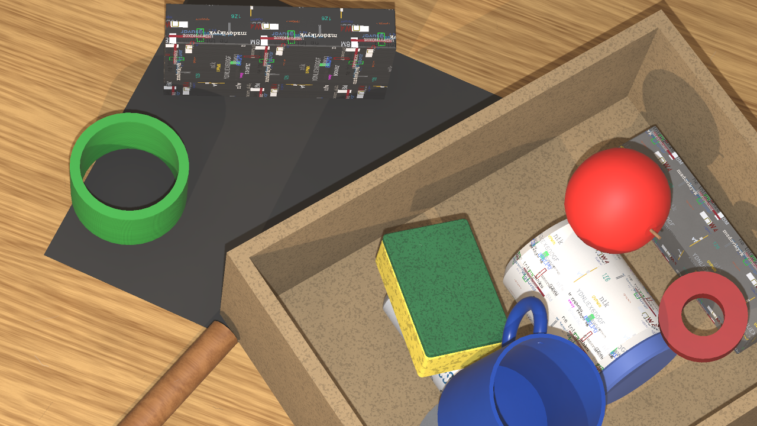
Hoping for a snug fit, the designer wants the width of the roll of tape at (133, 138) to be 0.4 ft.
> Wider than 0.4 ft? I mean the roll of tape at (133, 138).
no
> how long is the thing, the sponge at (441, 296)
Approximately 0.4 ft.
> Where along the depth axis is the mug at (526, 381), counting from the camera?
The camera is 5.4 ft from the mug at (526, 381).
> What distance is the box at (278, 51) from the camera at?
The depth is 5.8 ft.
